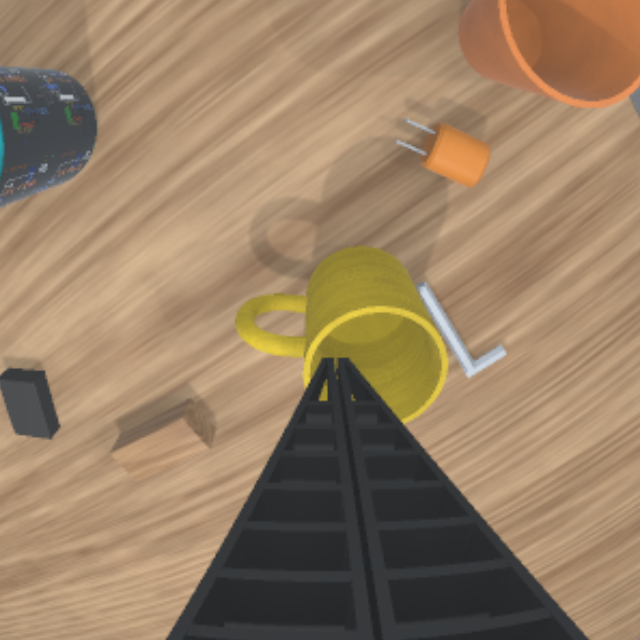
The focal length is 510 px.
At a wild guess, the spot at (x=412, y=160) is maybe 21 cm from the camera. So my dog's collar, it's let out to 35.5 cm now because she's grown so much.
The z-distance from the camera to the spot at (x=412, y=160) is 28 cm.
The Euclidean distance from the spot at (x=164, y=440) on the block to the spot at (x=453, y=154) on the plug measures 25.7 cm.
